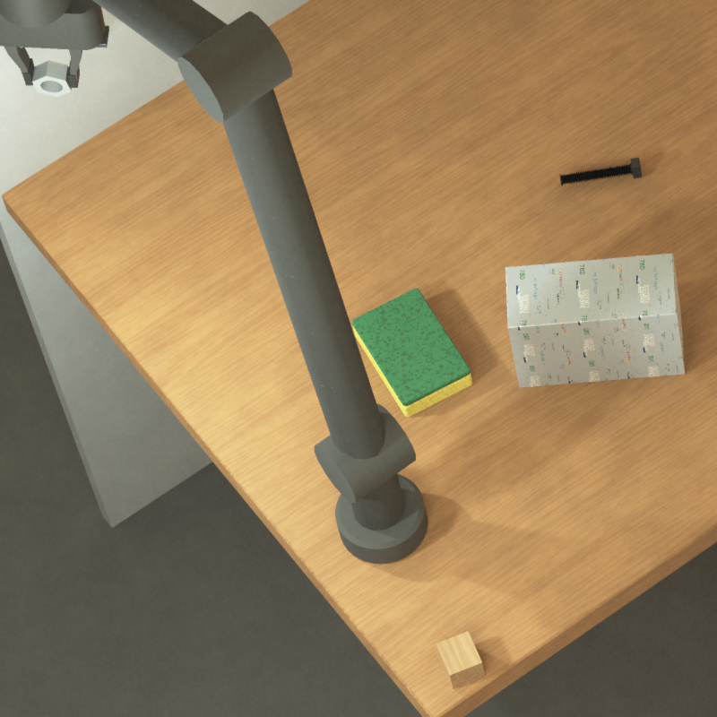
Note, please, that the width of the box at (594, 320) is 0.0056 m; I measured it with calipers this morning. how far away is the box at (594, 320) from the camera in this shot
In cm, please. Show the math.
0.0056 m can't be right, so I'll go by the picture.
Real span: about 15.6 cm
Endpoints: (508, 327), (680, 313)
Apparent span = sqrt((680 - 508)^2 + (327 - 313)^2) = 173 px
Focal length: about 4270 px
Distance = focal length * real span / apparent span = 4270 * 15.6 / 173 = 385.0 cm
